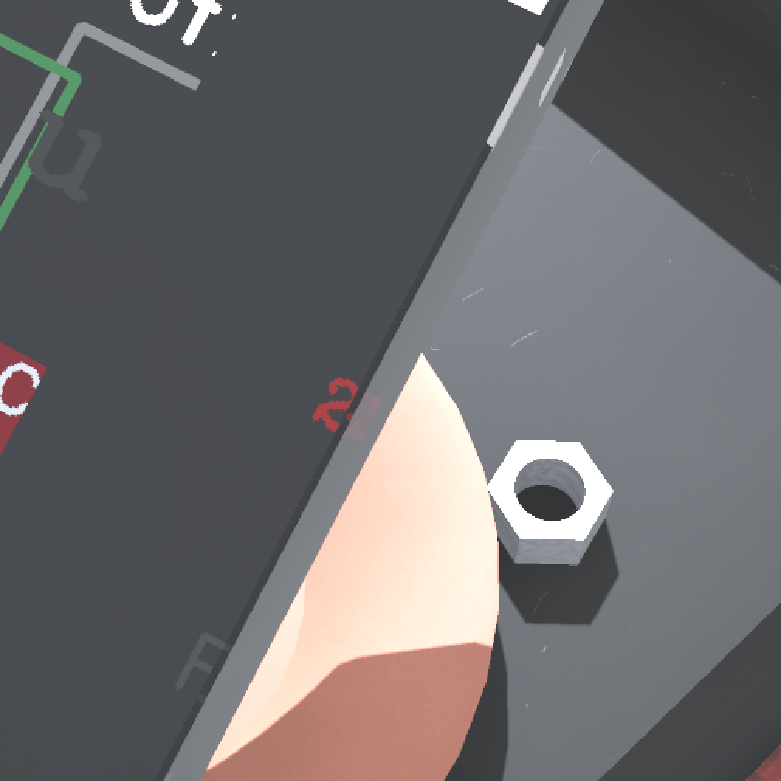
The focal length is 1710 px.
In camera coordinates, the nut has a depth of 307 millimeters.
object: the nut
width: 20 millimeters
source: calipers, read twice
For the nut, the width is 20 millimeters.
